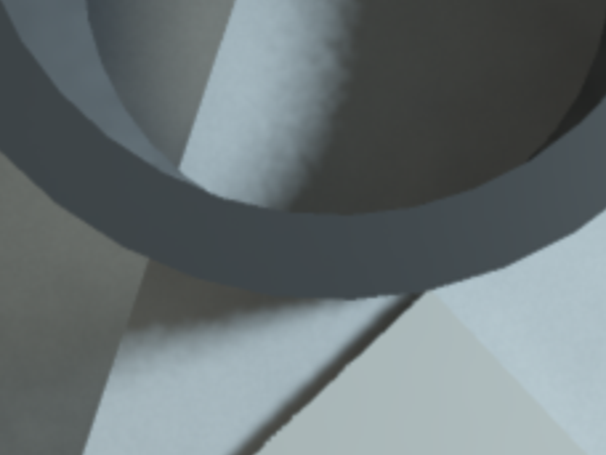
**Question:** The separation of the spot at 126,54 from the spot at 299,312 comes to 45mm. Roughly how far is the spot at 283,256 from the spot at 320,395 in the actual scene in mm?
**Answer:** About 47mm.

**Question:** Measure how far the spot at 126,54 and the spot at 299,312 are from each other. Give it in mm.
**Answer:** 45mm.

